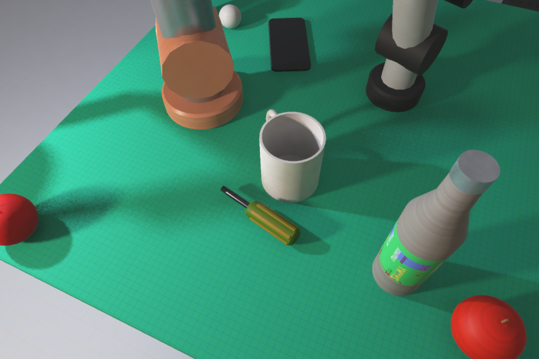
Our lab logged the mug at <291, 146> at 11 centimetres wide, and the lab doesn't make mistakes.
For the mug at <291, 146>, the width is 11 centimetres.
